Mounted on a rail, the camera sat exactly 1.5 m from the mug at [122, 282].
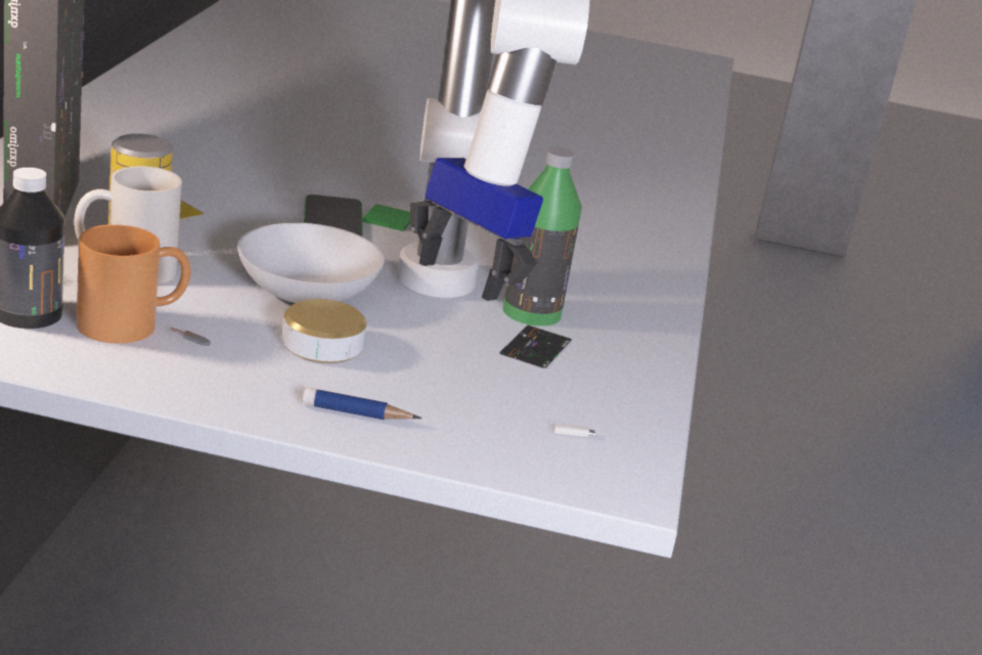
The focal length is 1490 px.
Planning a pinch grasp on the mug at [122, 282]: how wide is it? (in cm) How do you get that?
Distance ≈ 150.0 cm (given)
Edge pixels: (78, 282), (187, 286)
Size in pixels = √((187 - 78)² + (286 - 282)²) = 109 px
Real size = distance × size in pixels / focal length = 150.0 × 109 / 1490 = 11.0 cm
